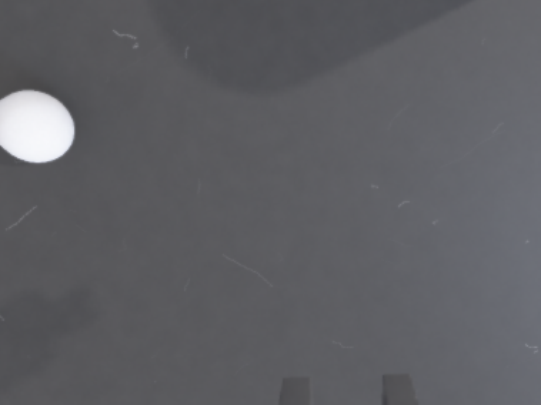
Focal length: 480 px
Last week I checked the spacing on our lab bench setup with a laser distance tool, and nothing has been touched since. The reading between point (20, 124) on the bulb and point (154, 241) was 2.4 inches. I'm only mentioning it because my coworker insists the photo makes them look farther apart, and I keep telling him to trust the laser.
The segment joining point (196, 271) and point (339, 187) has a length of 2.7 inches.
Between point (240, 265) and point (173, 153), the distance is 2 inches.
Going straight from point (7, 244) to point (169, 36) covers 4.2 inches.
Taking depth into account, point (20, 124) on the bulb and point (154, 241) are 2.4 inches apart.
